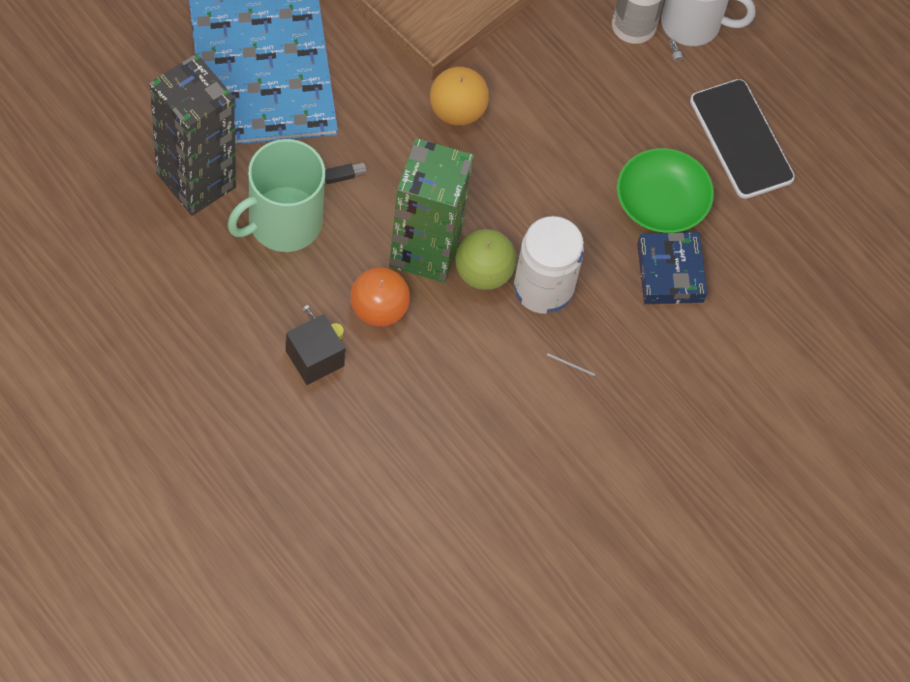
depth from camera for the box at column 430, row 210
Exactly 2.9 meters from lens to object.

2.9 meters.

